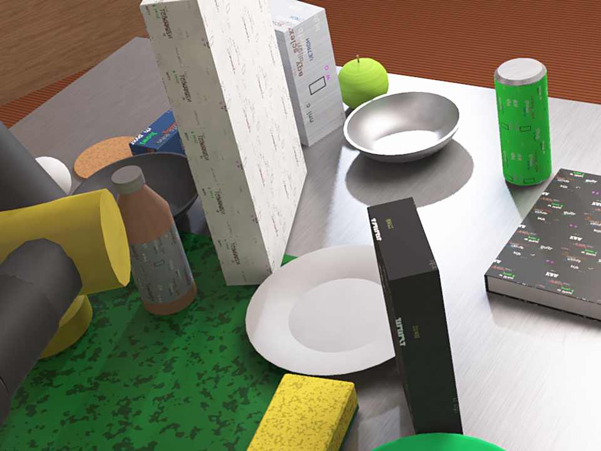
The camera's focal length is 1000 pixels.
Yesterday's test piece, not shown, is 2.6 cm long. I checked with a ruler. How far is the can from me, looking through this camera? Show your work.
True size ~ 14.0 cm
Opposite edges: (519, 58), (528, 186)
Size in the image = sqrt((528 - 519)**2 + (186 - 58)**2) = 128 px
Distance = focal length * true size / size in the image = 1000 * 14.0 / 128 = 109.4 cm
